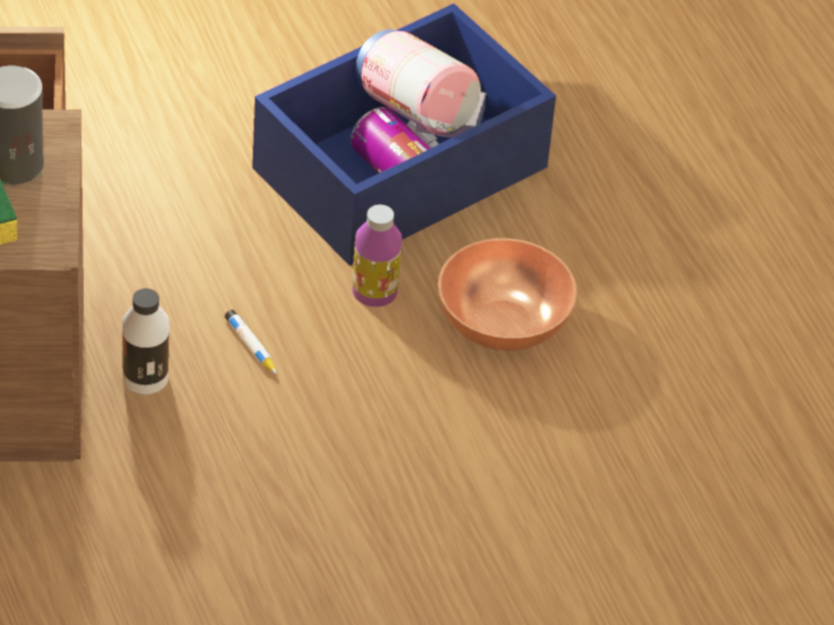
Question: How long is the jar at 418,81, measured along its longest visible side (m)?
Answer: 0.16 m

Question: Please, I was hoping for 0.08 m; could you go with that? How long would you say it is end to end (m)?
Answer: 0.16 m

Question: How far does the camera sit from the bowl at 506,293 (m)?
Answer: 4.08 m

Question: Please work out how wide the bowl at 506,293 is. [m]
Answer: 0.16 m

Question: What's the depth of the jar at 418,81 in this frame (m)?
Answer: 4.09 m

